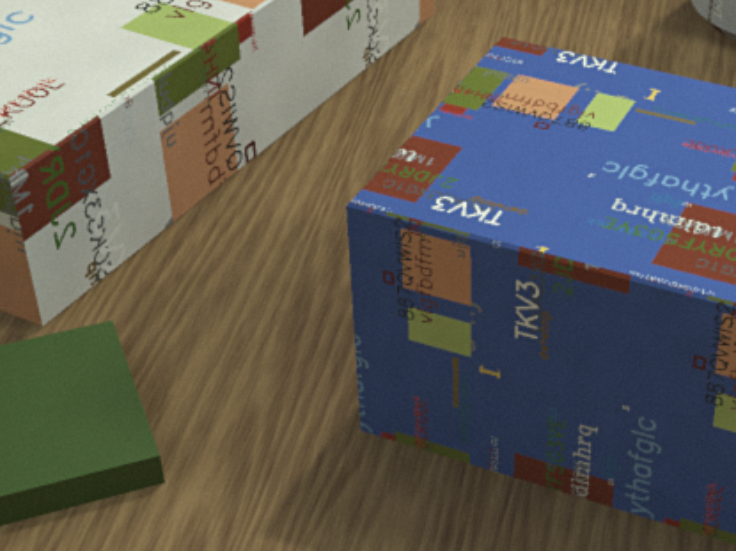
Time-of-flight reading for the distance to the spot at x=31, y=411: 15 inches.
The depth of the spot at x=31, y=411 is 15 inches.
